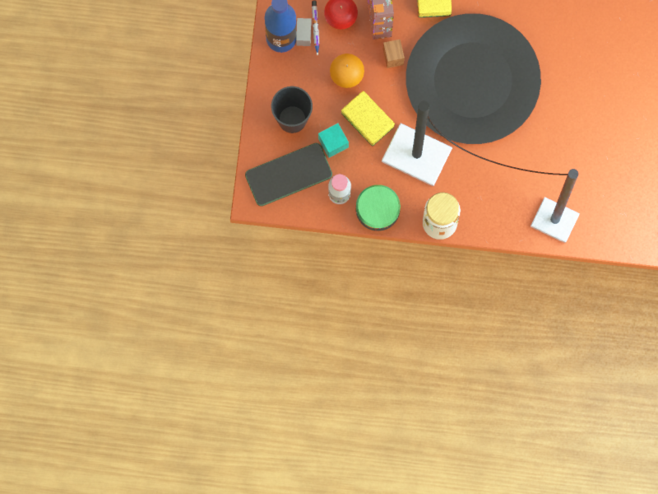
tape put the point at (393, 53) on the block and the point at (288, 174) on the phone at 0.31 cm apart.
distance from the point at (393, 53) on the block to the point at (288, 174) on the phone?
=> That 0.31 cm doesn't fit this picture. I'd estimate 0.31m.
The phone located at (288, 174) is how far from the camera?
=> Around 5.21m
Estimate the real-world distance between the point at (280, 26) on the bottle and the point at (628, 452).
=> Around 1.28m
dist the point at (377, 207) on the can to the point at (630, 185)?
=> Around 0.49m
